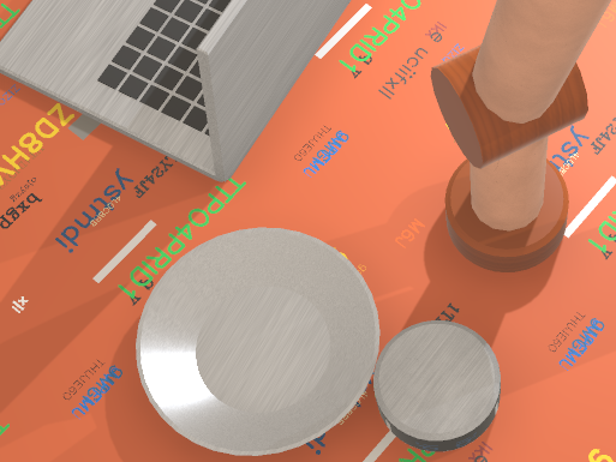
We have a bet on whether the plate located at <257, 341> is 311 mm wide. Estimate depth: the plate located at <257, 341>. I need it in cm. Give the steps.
Physical size ≈ 16.5 cm
Edge pixels: (136, 342), (378, 342)
Size in the image = 378 − 136 = 242 px
Focal length ≈ 1340 px
Distance = focal length × physical size ÷ size in the image = 1340 × 16.5 ÷ 242 = 91.4 cm
